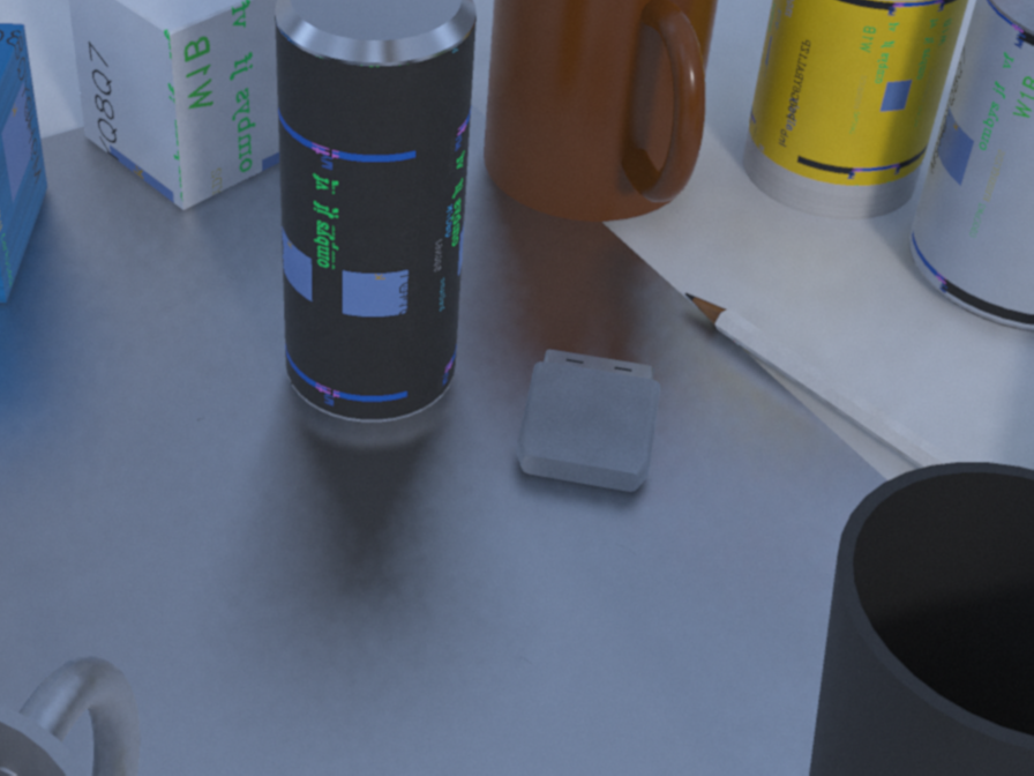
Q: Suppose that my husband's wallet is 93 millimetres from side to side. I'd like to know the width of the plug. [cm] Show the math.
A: Distance from the camera ≈ 47.1 cm
Edge pixels: (525, 409), (653, 431)
Span in pixels = √((653 − 525)² + (431 − 409)²) = 130 px
Focal length ≈ 1590 px
Real span = distance from the camera × span in pixels ÷ focal length = 47.1 × 130 ÷ 1590 = 3.9 cm
